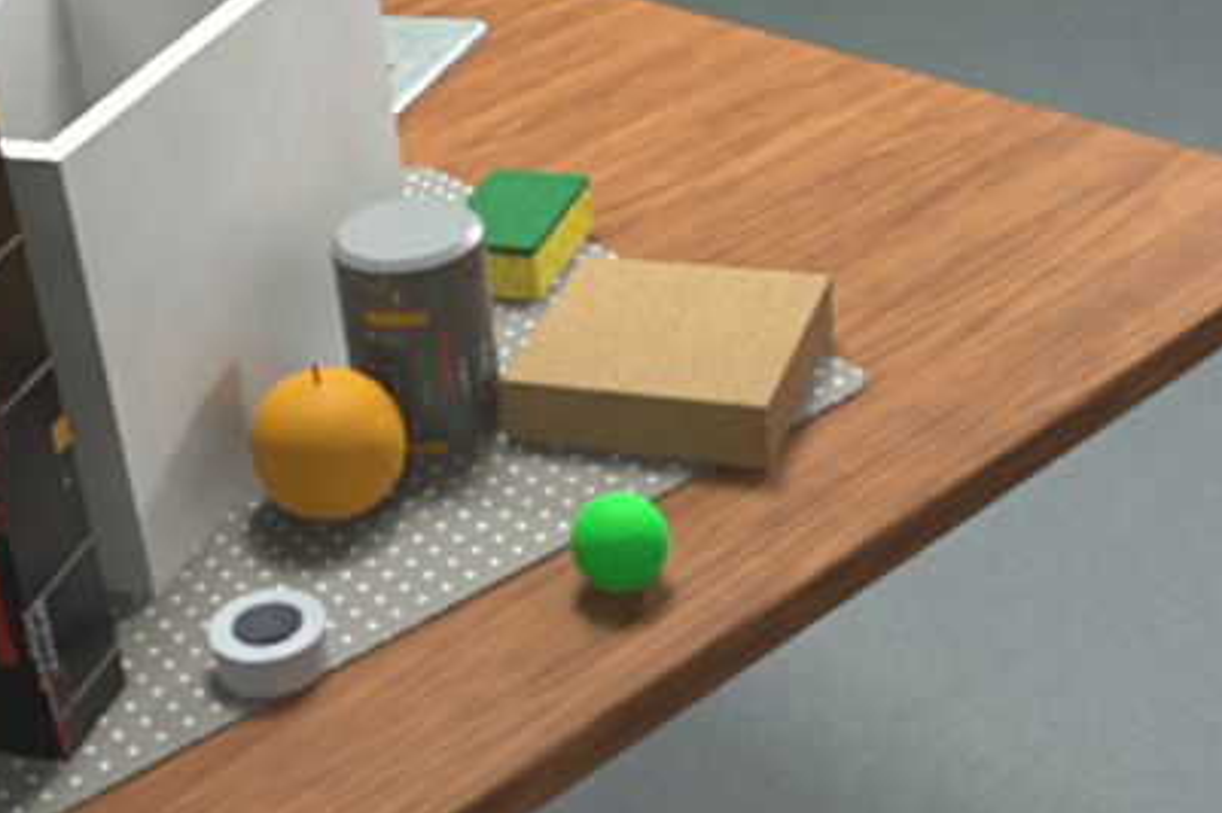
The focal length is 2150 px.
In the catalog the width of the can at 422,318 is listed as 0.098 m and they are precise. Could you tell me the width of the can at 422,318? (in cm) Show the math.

Actual span ≈ 9.8 cm (from the question)
Answer: 9.8 cm
